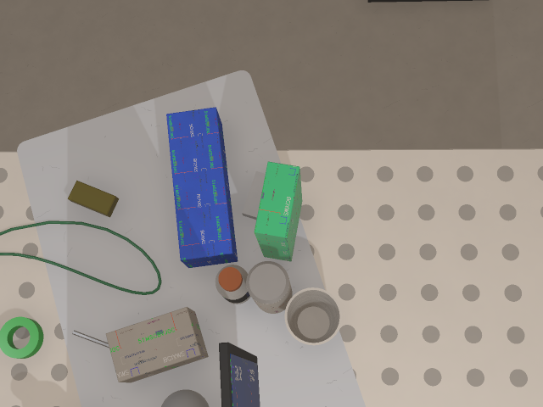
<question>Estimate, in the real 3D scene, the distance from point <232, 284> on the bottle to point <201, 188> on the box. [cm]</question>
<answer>14.4</answer>
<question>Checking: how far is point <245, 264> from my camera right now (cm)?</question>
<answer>104.4</answer>
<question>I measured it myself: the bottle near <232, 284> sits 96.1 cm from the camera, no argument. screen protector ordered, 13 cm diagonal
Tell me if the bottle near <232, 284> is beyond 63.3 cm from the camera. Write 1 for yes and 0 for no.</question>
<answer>1</answer>
